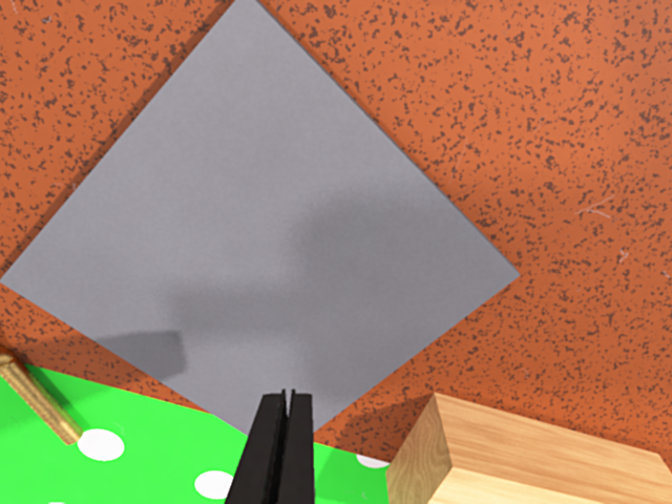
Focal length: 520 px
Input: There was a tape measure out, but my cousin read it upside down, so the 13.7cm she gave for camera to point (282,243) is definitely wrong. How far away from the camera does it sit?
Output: Relative to the camera, point (282,243) sits at a depth of 10.9cm.
